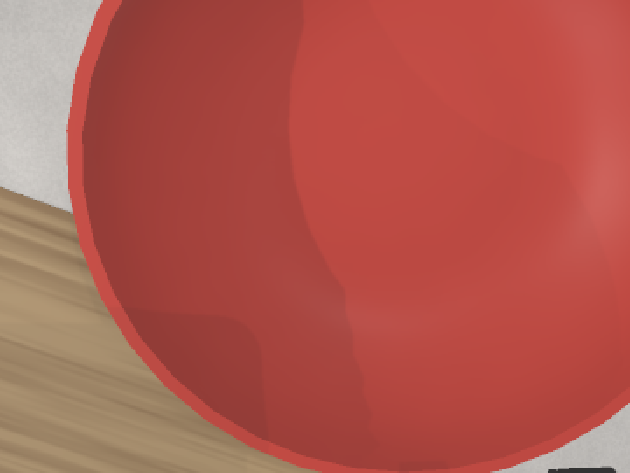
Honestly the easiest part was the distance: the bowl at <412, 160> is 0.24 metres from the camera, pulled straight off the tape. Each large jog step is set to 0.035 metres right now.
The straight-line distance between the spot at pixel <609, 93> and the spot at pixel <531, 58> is 0.021 metres.
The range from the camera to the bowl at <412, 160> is 0.24 metres.
